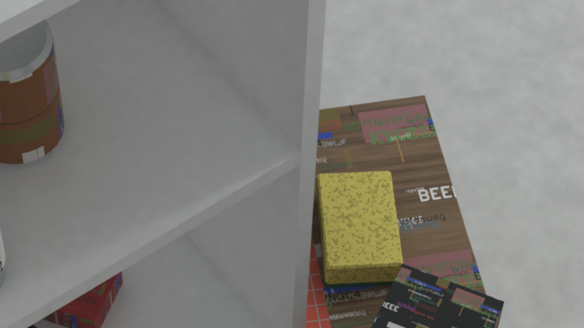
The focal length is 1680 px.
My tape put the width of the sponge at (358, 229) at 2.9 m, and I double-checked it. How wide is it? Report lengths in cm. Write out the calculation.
2.9 m can't be right, so I'll go by the picture.
Depth ≈ 161.3 cm
Edges: (319, 233), (397, 225)
Span in the image = √((397 − 319)² + (233 − 225)²) = 78 px
Real span = depth × span in the image ÷ focal length = 161.3 × 78 ÷ 1680 = 7.5 cm
